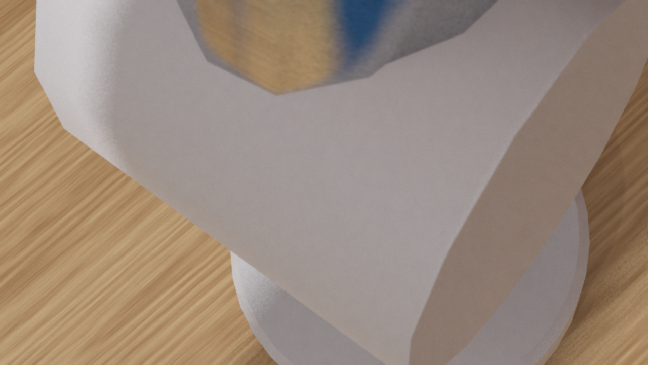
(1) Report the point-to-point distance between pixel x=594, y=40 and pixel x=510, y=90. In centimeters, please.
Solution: 2.2 cm
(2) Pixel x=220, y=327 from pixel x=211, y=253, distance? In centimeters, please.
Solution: 3.5 cm
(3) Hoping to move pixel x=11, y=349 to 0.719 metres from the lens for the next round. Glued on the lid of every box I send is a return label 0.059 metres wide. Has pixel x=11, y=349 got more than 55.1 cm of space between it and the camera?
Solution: no
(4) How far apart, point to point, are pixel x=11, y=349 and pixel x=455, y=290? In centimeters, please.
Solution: 27.3 cm
